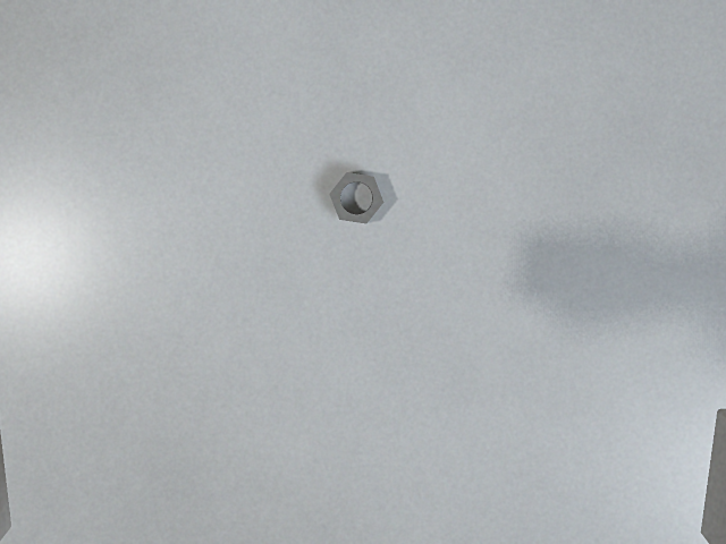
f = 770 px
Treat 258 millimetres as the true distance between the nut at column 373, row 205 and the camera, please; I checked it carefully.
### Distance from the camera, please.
The camera sees the nut at column 373, row 205 at a depth of 258 millimetres.

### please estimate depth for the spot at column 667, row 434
The distance between the lens and the spot at column 667, row 434 is 276 millimetres.

